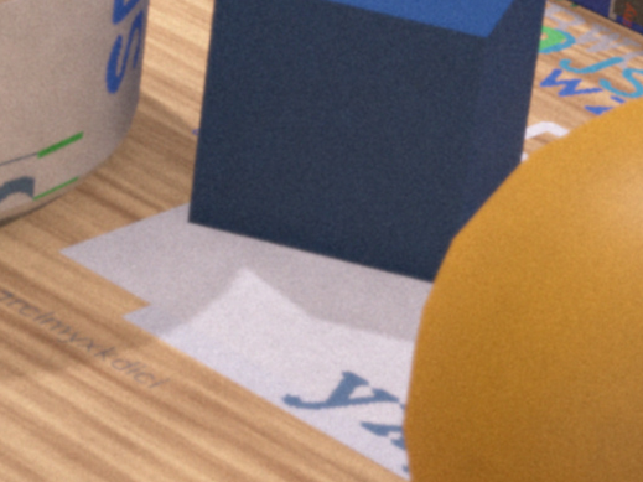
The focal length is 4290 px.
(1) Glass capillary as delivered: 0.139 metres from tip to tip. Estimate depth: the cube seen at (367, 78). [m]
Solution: 0.459 metres
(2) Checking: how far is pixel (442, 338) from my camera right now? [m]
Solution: 0.376 metres
